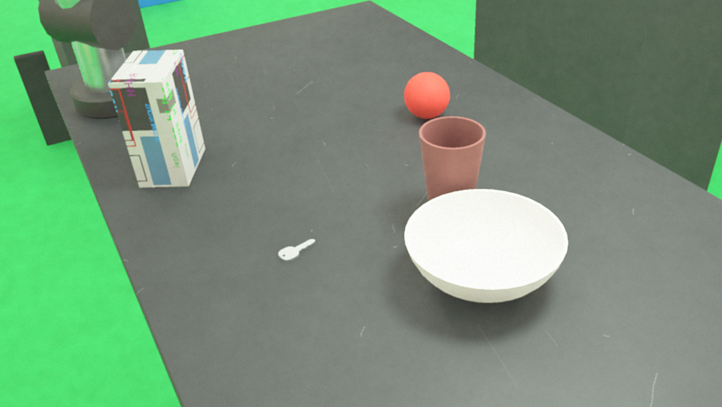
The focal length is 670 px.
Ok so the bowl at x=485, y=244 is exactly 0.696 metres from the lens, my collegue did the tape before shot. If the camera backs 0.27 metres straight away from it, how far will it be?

0.966 metres

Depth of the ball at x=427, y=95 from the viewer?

0.896 metres

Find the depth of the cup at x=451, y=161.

0.688 metres

